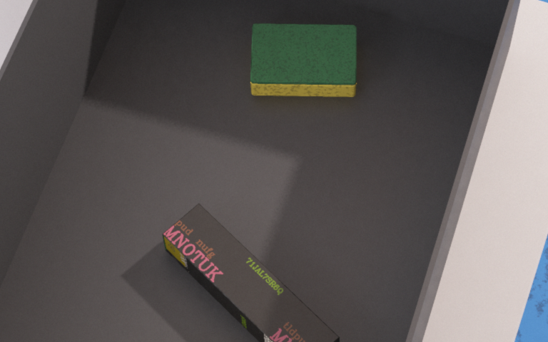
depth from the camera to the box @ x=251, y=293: 1.37 m
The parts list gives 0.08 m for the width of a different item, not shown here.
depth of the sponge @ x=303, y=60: 1.5 m
